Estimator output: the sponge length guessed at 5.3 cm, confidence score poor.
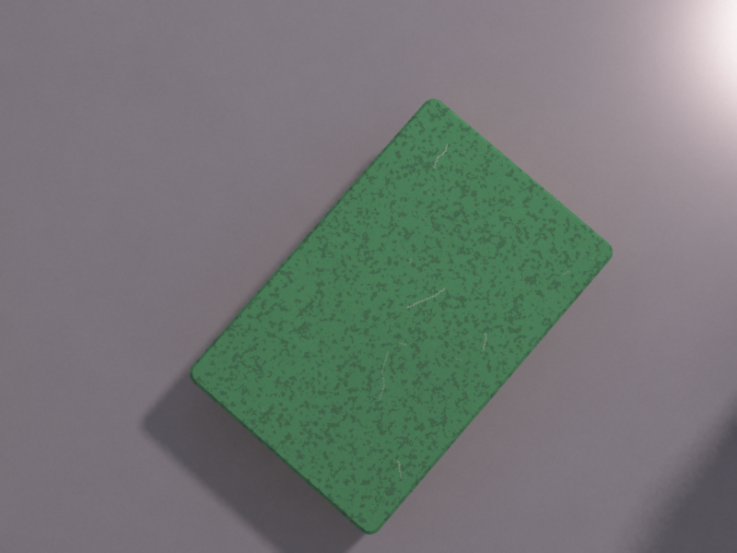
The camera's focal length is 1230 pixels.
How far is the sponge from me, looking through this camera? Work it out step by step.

Physical size ≈ 11.0 cm
Endpoints: (277, 457), (522, 170)
Size in pixels = √((522 - 277)² + (457 - 170)²) = 377 px
Depth = focal length · physical size / size in pixels = 1230 · 11.0 / 377 = 35.9 cm
